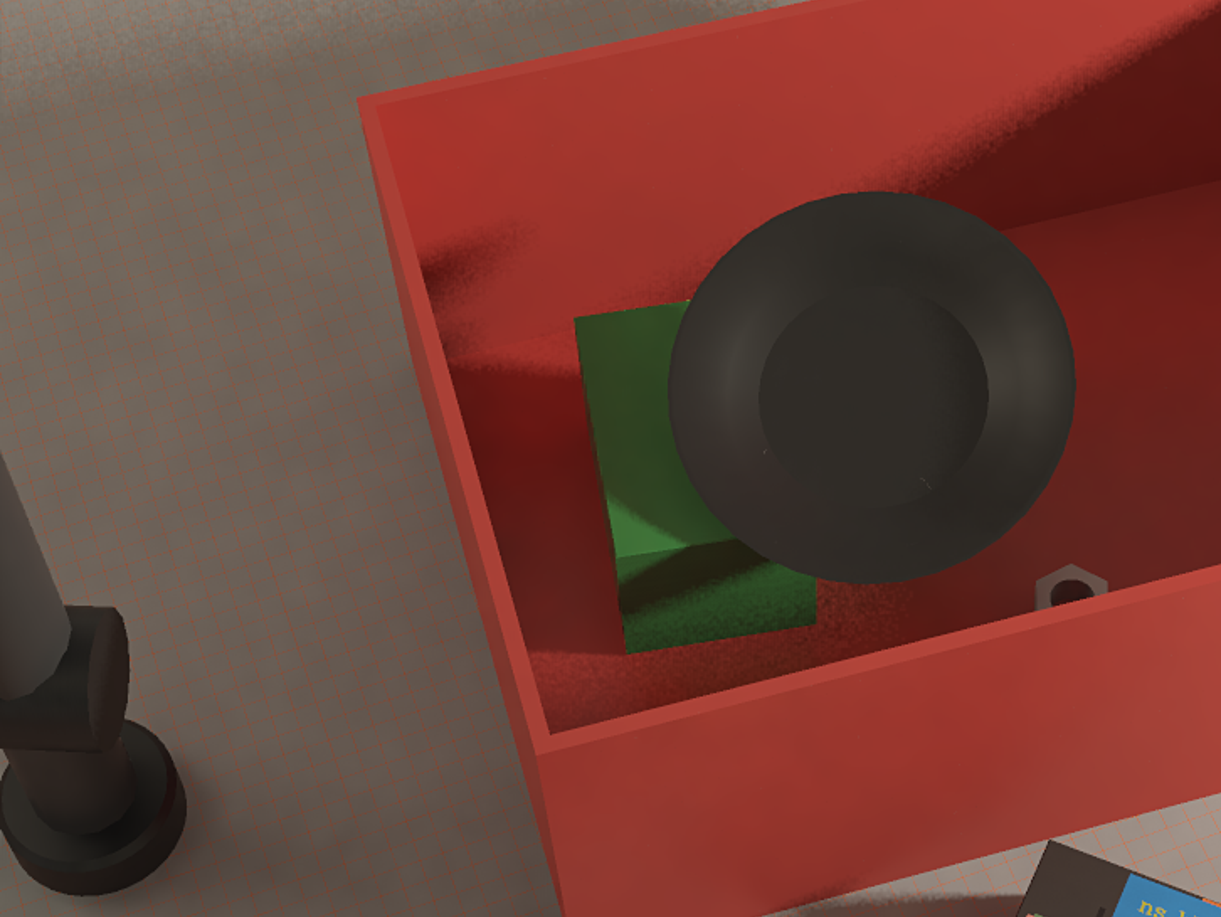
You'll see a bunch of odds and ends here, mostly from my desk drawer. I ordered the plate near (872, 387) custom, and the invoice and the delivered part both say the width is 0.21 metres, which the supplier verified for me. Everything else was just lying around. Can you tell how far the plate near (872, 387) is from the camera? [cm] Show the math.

True span = 21.0 cm (as stated)
Opposite edges: (668, 386), (1075, 386)
Span in the image = 1075 − 668 = 407 px
Focal length ≈ 2760 px
Distance = focal length × true span ÷ span in the image = 2760 × 21.0 ÷ 407 = 142.4 cm
